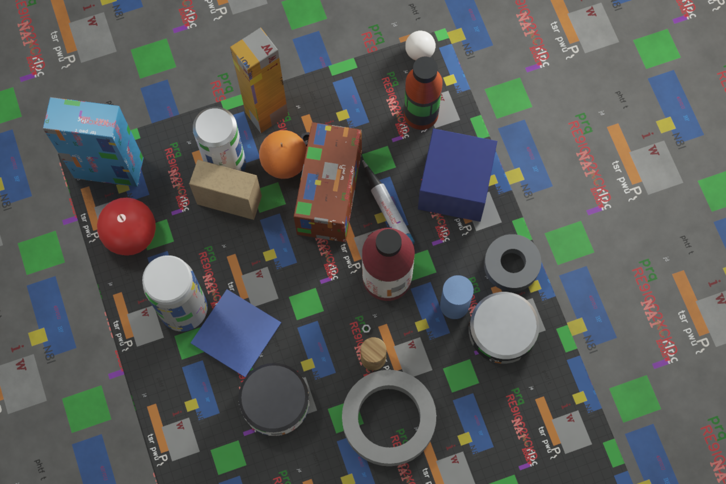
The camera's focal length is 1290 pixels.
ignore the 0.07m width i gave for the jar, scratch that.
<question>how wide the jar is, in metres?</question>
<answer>About 0.06 m.</answer>
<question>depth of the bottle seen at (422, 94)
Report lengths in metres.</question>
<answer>About 1.59 m.</answer>
